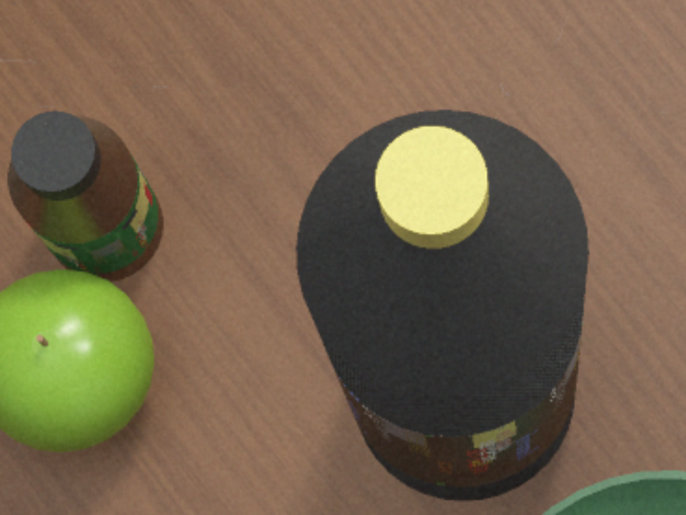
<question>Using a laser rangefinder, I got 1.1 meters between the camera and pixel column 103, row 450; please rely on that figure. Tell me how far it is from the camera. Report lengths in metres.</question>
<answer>1.1 meters</answer>
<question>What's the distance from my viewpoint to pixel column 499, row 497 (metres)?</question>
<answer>1.08 meters</answer>
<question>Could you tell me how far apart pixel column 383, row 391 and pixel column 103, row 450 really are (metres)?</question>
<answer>0.29 meters</answer>
